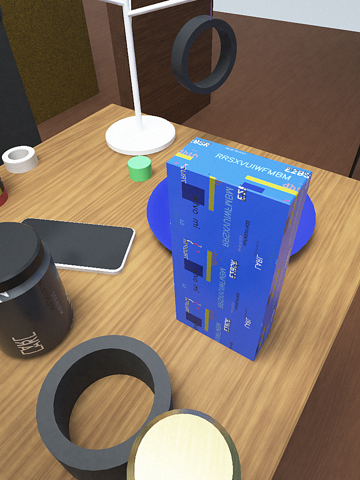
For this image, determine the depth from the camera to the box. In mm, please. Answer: roughly 257 mm
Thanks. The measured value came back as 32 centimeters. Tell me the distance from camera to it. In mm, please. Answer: 320 mm
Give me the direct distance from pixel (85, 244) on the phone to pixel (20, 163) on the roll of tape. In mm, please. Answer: roughly 267 mm
